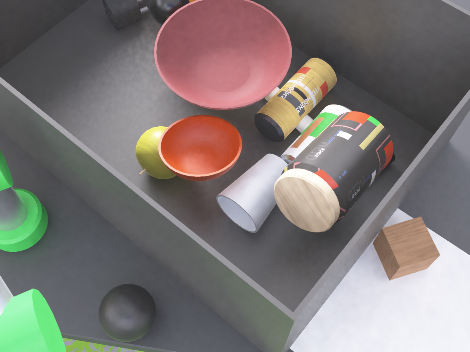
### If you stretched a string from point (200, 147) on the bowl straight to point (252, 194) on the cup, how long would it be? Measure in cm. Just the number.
9.7

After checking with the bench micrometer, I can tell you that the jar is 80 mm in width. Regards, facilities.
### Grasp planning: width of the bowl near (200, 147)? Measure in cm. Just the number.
10.2

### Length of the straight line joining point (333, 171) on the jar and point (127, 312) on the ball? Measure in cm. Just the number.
27.5

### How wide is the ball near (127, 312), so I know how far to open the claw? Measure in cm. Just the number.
6.4

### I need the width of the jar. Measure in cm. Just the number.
8

